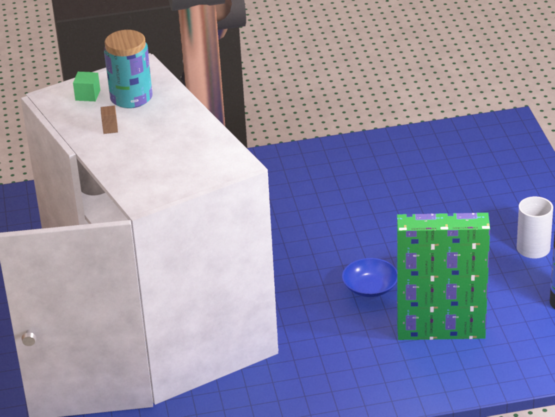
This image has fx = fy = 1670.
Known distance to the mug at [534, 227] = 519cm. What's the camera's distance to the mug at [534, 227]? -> 519cm.
